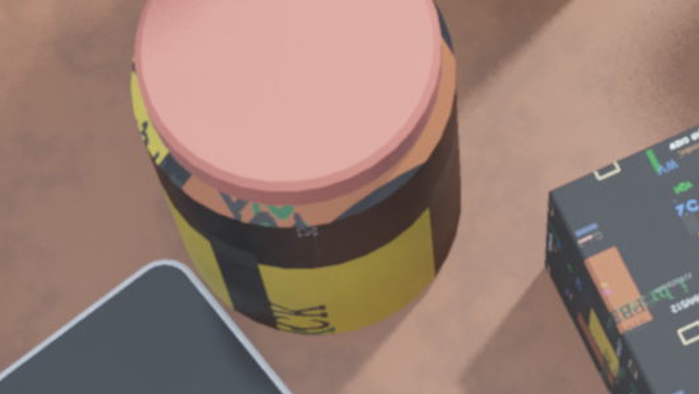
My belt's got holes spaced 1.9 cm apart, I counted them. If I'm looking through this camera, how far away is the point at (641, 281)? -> About 64 cm.
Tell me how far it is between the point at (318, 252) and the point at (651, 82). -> About 15.7 cm.
